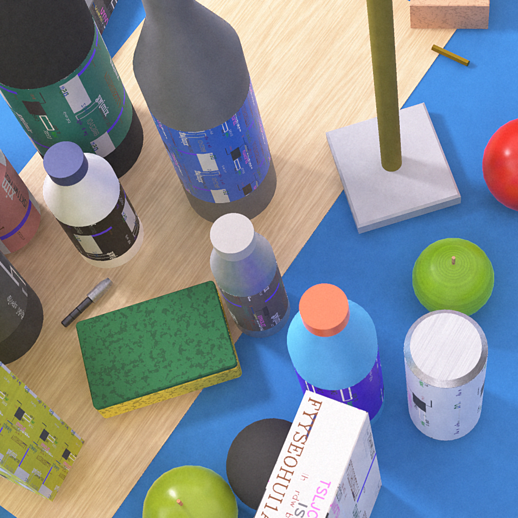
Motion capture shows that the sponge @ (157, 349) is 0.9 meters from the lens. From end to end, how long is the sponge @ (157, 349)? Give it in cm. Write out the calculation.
Distance from the camera = 90.0 cm, as given
Edges: (86, 371), (229, 327)
Apparent size = sqrt((229 - 86)^2 + (371 - 327)^2) = 150 px
Focal length ≈ 1150 px
True size = distance from the camera * apparent size / focal length = 90.0 * 150 / 1150 = 11.7 cm
